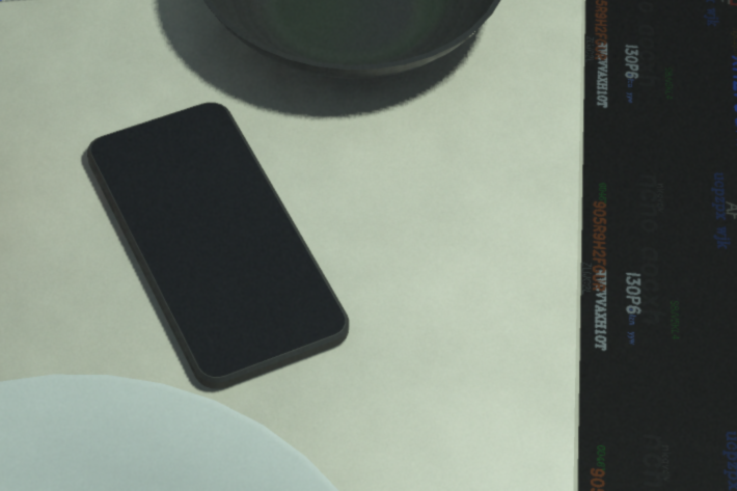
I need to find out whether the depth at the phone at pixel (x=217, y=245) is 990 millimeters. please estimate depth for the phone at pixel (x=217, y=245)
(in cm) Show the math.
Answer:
Actual span ≈ 7.3 cm
Endpoints: (145, 277), (285, 207)
Apparent span = √((285 − 145)² + (277 − 207)²) = 157 px
Focal length ≈ 1670 px
Depth = focal length × actual span / apparent span = 1670 × 7.3 / 157 = 77.6 cm
